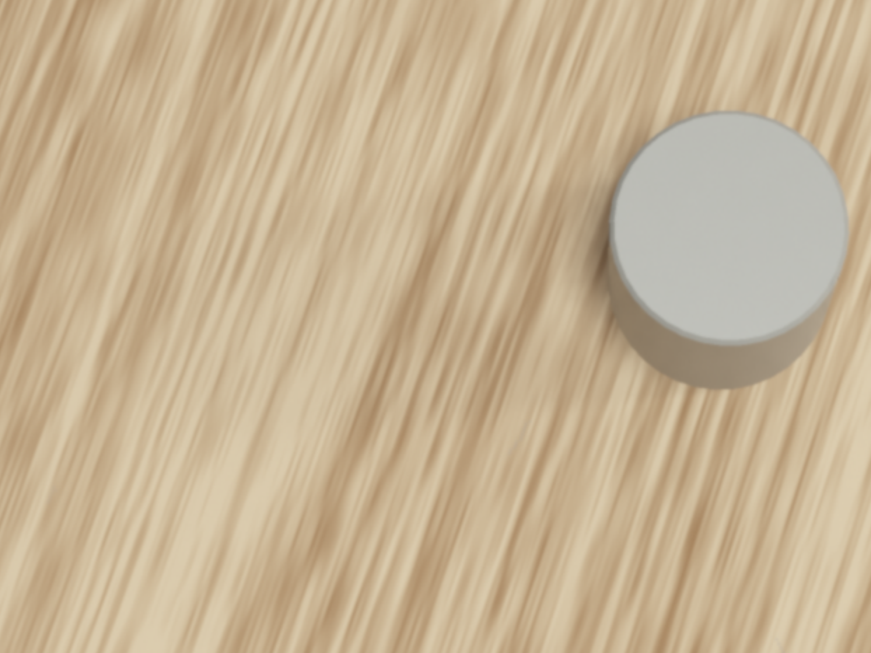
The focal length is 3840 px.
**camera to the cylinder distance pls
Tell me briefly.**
Around 0.501 m.

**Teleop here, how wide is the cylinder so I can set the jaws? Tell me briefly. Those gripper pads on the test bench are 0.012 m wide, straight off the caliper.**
I'd estimate 0.031 m.

